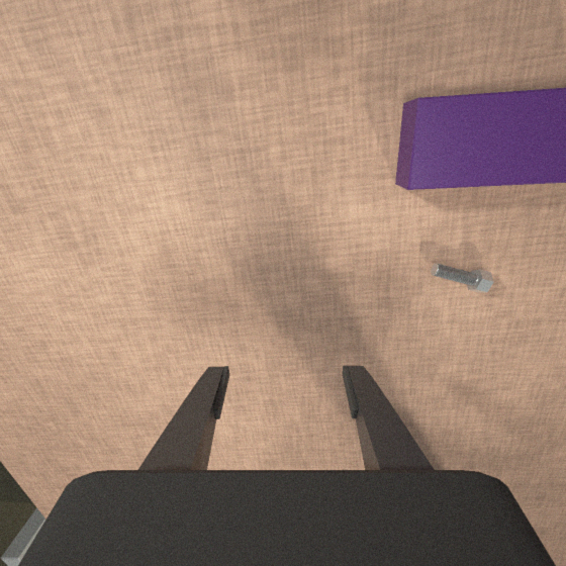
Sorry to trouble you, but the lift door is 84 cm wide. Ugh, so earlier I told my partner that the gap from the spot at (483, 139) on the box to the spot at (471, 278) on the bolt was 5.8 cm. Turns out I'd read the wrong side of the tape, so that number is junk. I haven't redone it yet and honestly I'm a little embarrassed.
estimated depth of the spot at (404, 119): 15.1 cm
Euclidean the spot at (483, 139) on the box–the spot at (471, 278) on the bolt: 7.9 cm
